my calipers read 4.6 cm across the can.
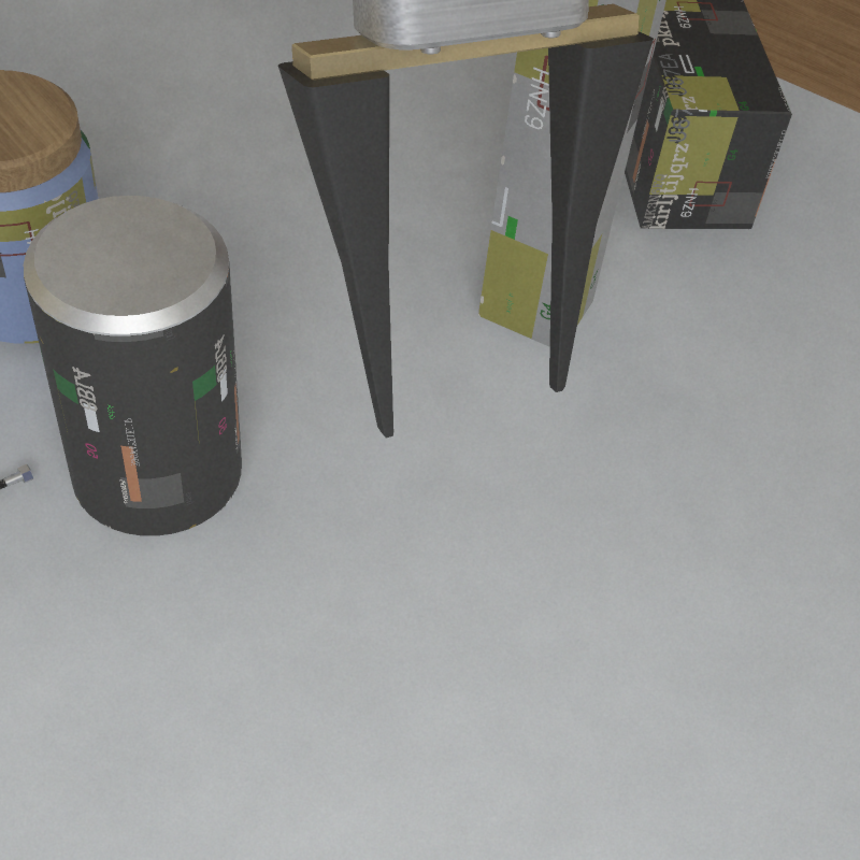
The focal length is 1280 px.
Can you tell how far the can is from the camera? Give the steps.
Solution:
Physical size = 4.6 cm (from the question)
Opposite edges: (50, 386), (233, 344)
Size in the image = sqrt((233 - 50)^2 + (386 - 344)^2) = 188 px
Depth = focal length * physical size / size in the image = 1280 * 4.6 / 188 = 31.3 cm
